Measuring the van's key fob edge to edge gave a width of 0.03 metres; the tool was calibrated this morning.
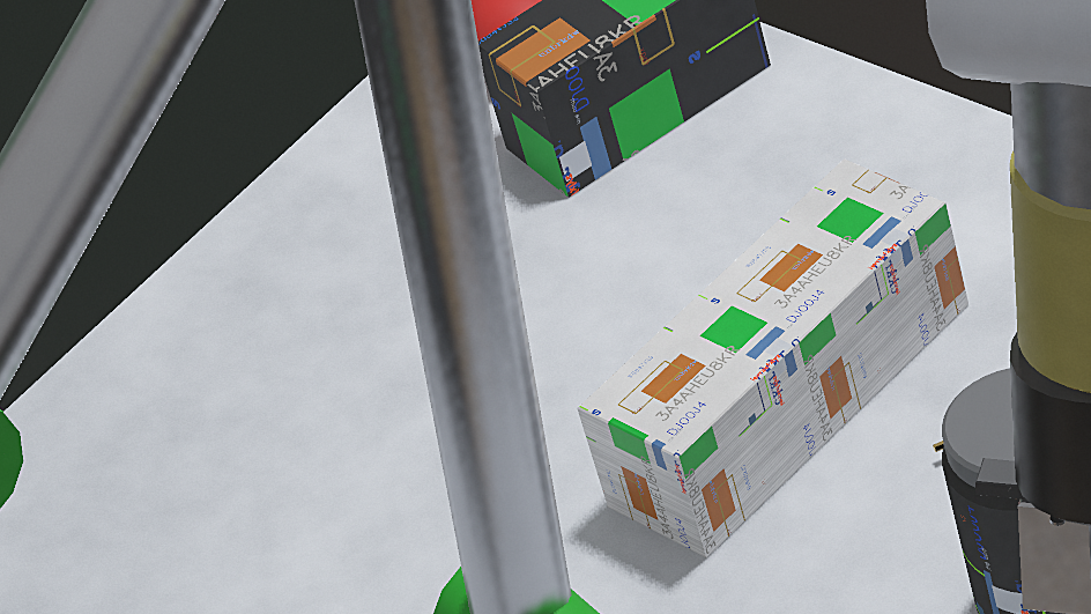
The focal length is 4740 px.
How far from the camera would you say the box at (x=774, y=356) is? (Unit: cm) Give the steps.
Physical size ≈ 9.3 cm
Edge pixels: (709, 285), (843, 423)
Size in pixels = √((843 − 709)² + (423 − 285)²) = 192 px
Distance = focal length × physical size ÷ size in pixels = 4740 × 9.3 ÷ 192 = 229.6 cm
